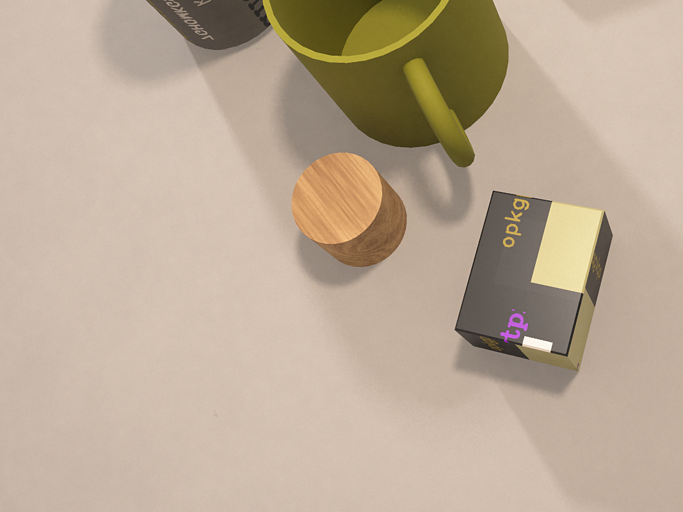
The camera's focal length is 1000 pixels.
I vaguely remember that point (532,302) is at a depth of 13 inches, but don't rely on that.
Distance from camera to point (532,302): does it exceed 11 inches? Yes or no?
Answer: Yes.
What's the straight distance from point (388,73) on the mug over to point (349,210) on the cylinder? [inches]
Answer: 2.6
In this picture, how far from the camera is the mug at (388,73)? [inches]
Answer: 16.2
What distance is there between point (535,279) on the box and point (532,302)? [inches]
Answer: 0.4
